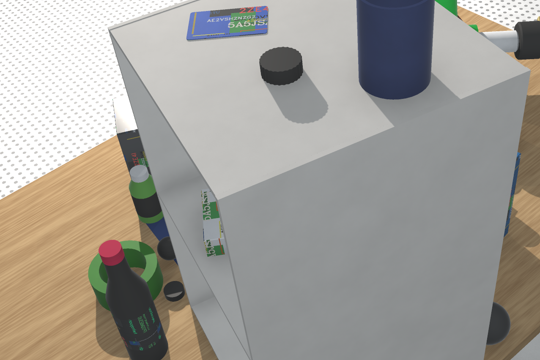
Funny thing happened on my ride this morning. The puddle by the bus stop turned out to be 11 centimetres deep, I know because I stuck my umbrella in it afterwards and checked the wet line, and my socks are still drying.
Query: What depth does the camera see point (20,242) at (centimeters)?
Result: 132.6 centimetres.
